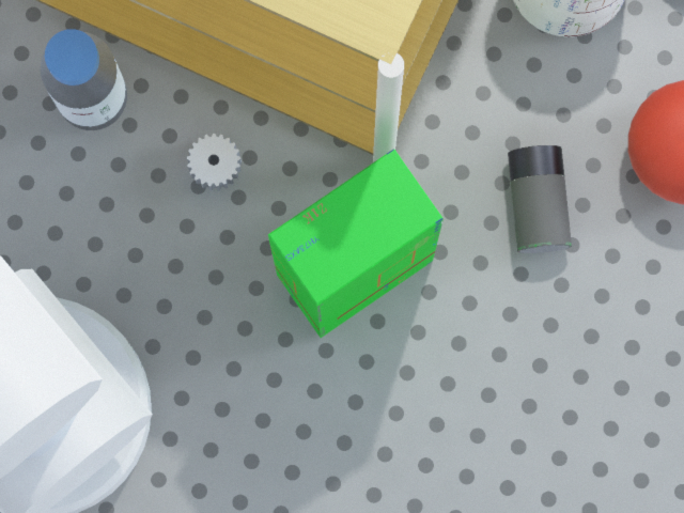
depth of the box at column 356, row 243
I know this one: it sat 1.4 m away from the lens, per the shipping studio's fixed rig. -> 1.4 m.
